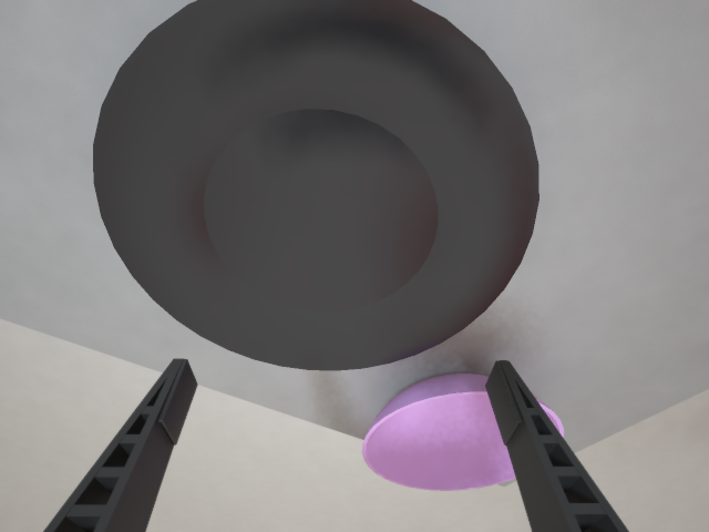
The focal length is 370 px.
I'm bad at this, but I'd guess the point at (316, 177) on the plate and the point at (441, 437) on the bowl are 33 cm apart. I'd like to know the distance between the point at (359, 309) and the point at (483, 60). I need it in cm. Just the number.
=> 15.8
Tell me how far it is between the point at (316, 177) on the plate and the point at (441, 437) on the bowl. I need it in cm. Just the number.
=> 27.3
